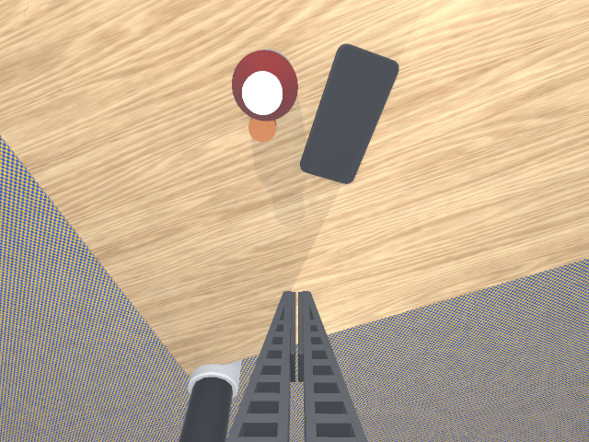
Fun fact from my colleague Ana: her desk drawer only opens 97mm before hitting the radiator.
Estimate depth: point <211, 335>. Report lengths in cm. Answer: around 56.9cm
